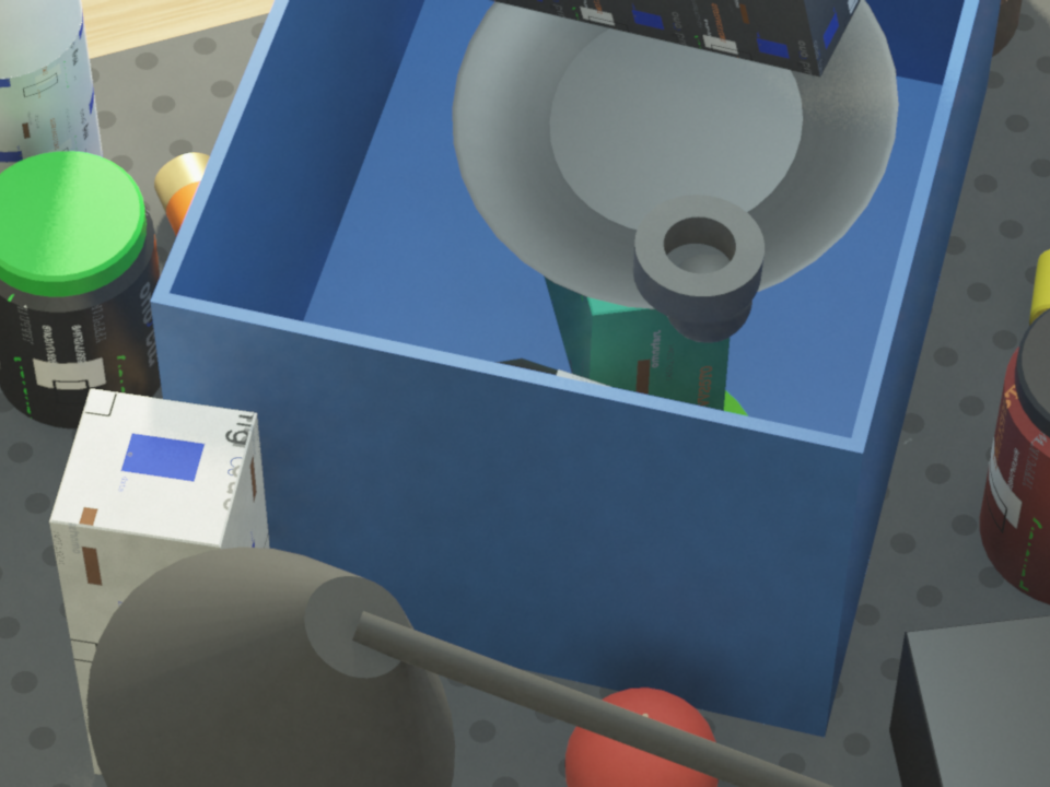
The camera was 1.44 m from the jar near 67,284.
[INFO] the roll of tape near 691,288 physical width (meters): 0.05
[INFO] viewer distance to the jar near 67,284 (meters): 1.44
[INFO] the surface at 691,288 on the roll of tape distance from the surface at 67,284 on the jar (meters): 0.25
